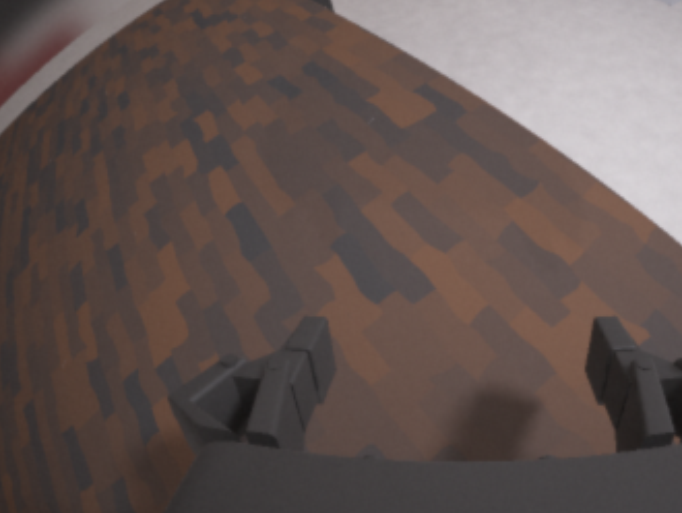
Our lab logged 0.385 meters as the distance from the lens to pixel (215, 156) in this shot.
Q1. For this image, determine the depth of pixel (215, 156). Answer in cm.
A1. 38.5 cm.

